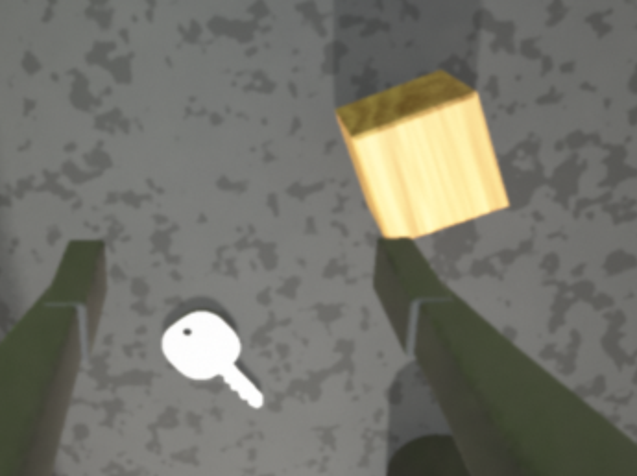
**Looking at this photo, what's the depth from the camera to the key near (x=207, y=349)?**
253 mm.

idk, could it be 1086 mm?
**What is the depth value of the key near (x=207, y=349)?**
253 mm.

